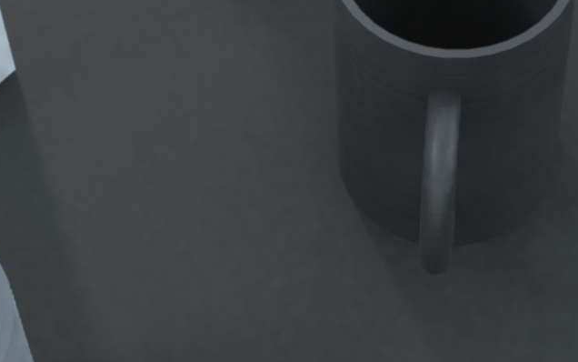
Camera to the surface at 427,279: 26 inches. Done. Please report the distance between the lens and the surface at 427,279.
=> 26 inches
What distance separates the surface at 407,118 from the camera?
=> 24 inches
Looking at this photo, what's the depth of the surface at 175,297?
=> 26 inches
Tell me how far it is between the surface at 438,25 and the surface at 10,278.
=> 6.5 inches
